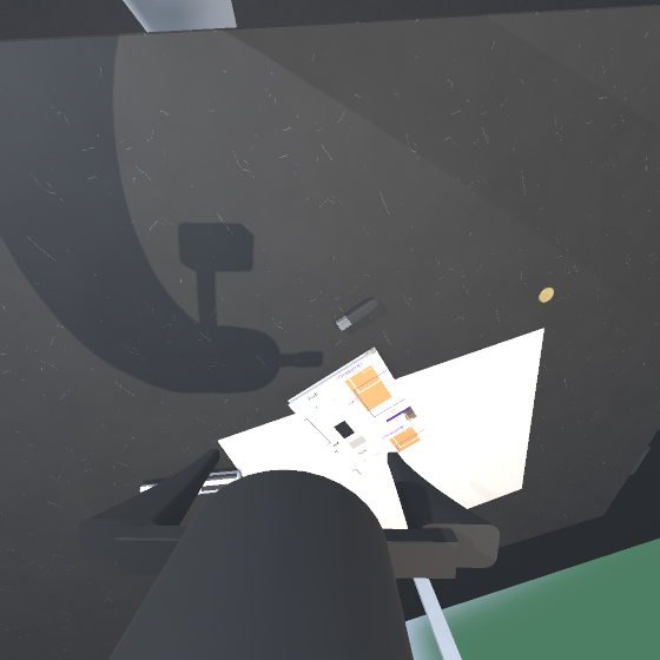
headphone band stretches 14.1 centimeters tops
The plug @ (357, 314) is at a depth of 31.7 centimeters.
